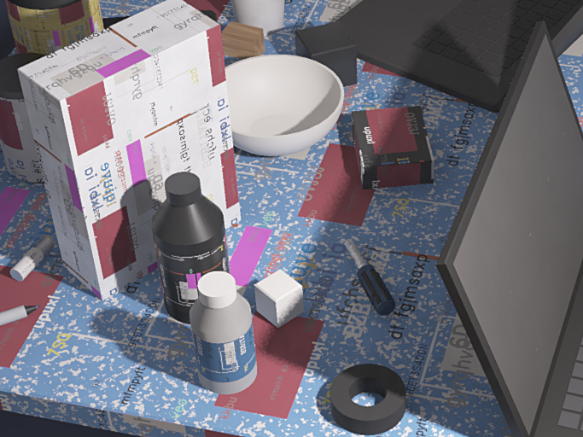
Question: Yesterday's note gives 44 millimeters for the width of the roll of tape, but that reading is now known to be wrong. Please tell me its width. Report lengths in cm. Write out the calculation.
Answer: Depth ≈ 111.3 cm
Endpoints: (330, 399), (405, 399)
Apparent size = 405 - 330 = 75 px
Focal length ≈ 1350 px
Actual size = depth * apparent size / focal length = 111.3 * 75 / 1350 = 6.2 cm
